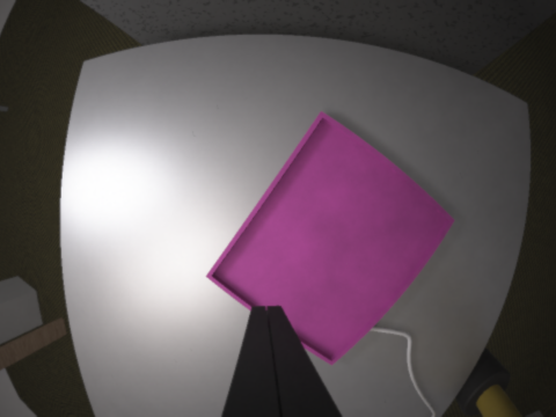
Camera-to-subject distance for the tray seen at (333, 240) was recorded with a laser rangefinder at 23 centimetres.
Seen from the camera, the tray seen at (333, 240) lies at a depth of 23 centimetres.
